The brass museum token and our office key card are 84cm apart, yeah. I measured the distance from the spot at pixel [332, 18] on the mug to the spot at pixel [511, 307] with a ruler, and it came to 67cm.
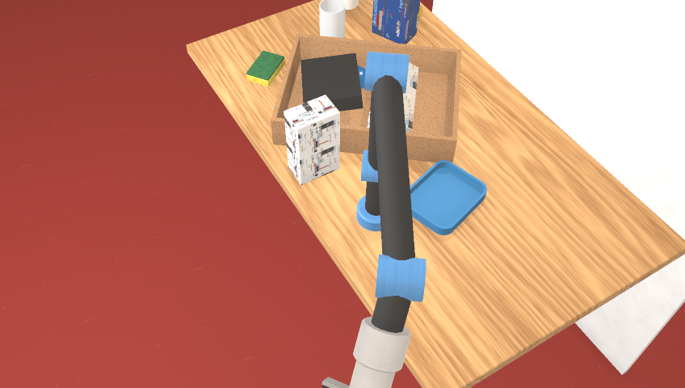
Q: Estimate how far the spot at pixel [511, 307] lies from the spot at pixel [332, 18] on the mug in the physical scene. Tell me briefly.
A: Straight line: 67cm.
